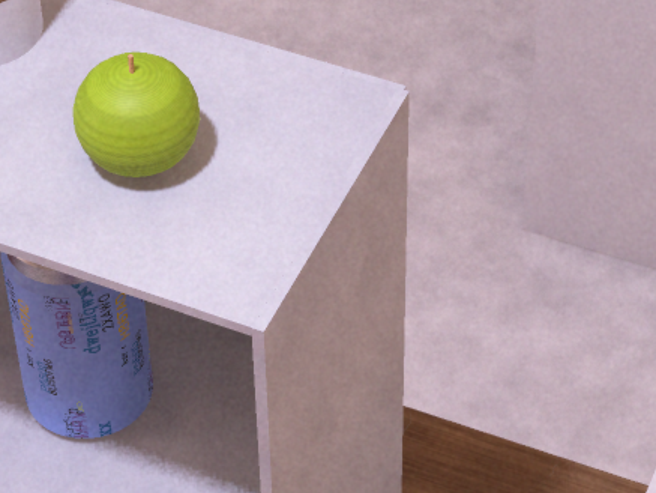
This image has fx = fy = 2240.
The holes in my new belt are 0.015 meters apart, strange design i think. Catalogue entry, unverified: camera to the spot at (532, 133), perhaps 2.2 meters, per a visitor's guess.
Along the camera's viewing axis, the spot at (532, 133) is 2.75 meters out.
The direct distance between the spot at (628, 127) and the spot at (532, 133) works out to 0.13 meters.
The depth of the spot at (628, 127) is 2.68 meters.
